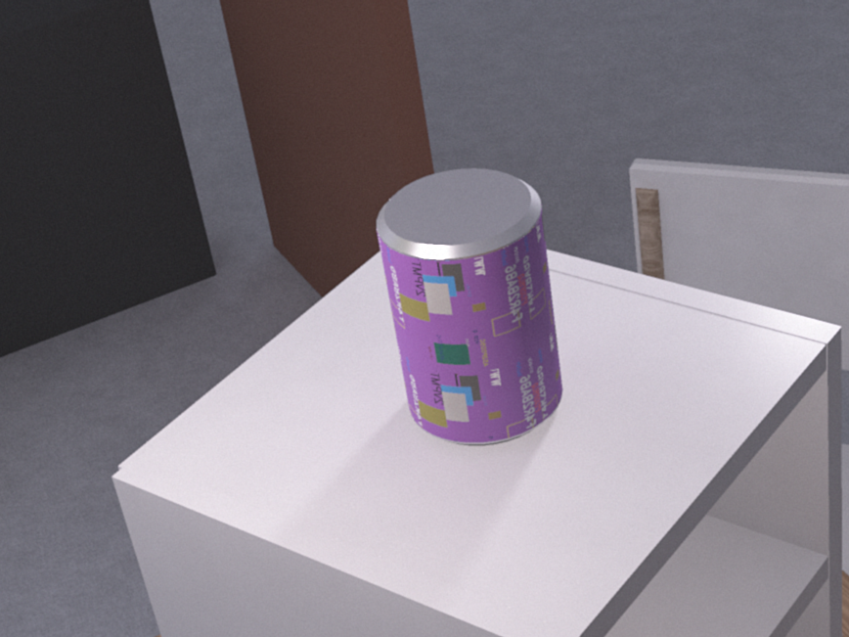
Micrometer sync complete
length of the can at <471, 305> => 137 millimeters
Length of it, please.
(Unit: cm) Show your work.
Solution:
Physical size ≈ 13.7 cm (from the question)
There's nothing to calculate: the length is 13.7 cm.
